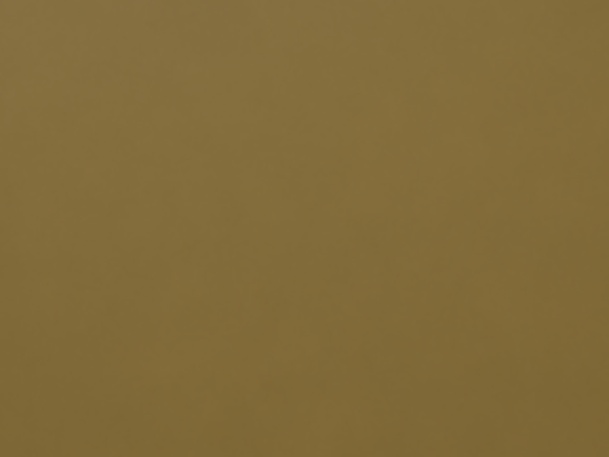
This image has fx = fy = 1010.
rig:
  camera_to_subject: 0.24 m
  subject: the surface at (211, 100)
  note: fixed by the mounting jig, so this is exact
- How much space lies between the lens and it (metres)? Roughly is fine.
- 0.24 m
